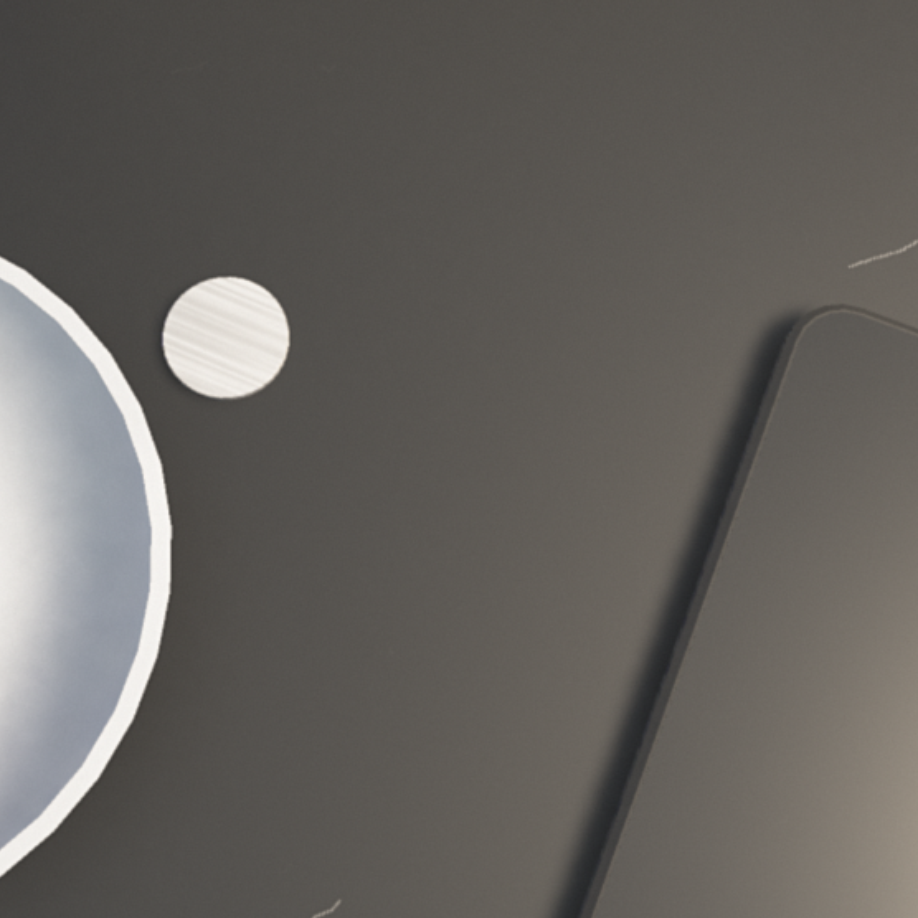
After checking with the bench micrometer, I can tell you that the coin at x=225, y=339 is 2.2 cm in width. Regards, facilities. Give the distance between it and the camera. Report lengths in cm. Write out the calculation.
True span ≈ 2.2 cm (as stated)
Edges: (164, 338), (288, 338)
Span in pixels = 288 - 164 = 124 px
Focal length ≈ 1850 px
Distance = focal length * true span / span in pixels = 1850 * 2.2 / 124 = 32.8 cm
